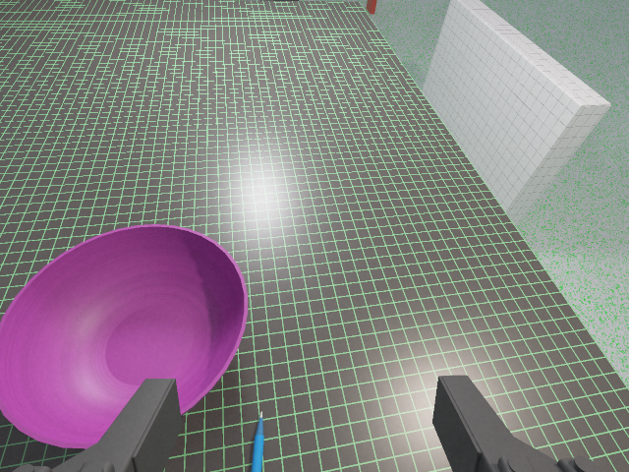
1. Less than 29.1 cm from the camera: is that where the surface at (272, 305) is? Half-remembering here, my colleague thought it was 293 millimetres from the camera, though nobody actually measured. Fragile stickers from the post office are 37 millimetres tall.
no
